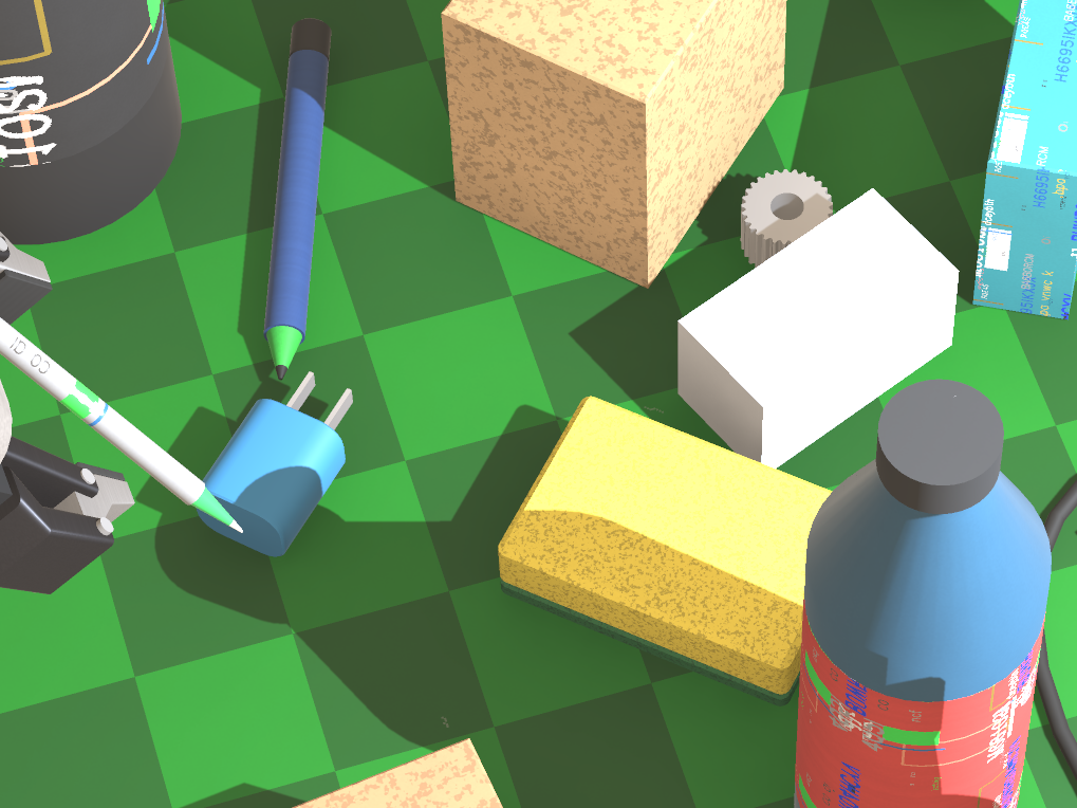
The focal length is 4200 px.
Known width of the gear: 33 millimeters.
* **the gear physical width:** 33 millimeters.
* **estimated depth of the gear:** 1513 millimeters.
